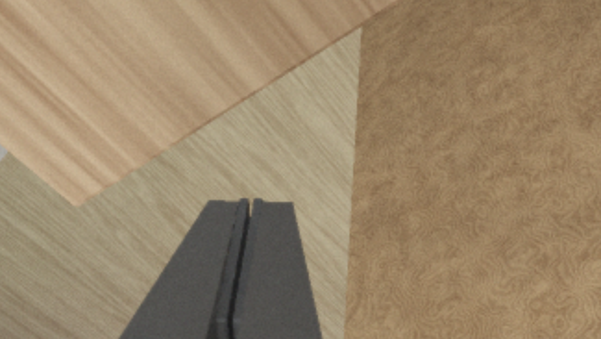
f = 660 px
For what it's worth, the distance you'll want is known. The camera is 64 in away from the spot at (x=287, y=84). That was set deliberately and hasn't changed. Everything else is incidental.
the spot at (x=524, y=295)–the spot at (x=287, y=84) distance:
47 in.
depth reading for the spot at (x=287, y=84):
64 in.
